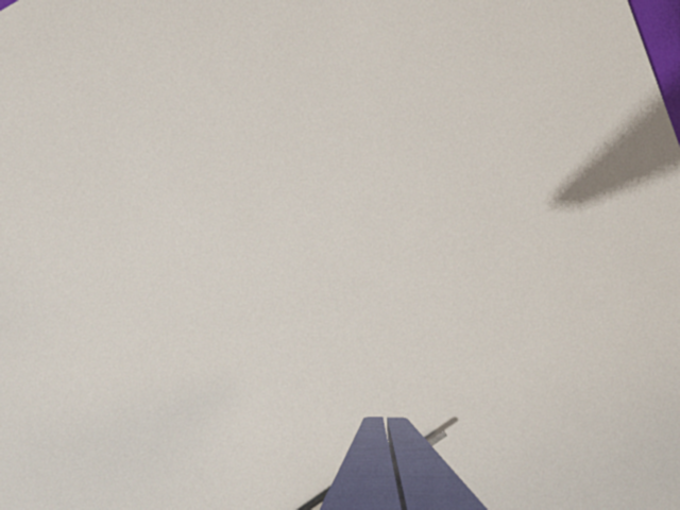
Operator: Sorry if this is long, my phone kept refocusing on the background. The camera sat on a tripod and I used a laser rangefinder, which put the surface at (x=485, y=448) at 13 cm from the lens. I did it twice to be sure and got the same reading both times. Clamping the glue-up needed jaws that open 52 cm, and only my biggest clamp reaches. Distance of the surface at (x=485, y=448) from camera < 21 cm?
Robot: Yes.
